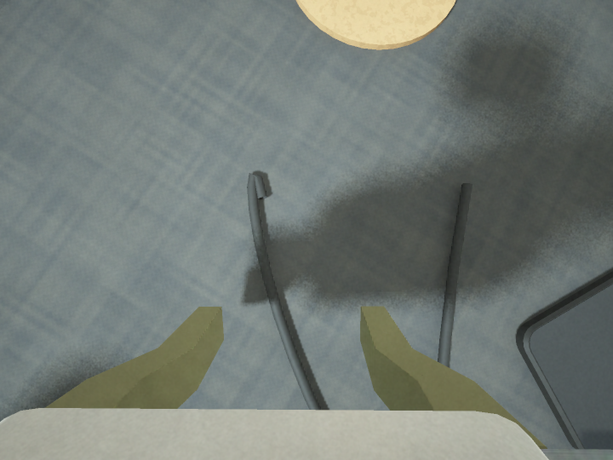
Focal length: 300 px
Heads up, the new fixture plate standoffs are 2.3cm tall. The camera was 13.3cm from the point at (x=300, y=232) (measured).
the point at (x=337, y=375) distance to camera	12.8cm
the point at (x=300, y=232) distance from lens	13.3cm
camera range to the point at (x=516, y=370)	13.3cm
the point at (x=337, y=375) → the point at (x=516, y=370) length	7.9cm
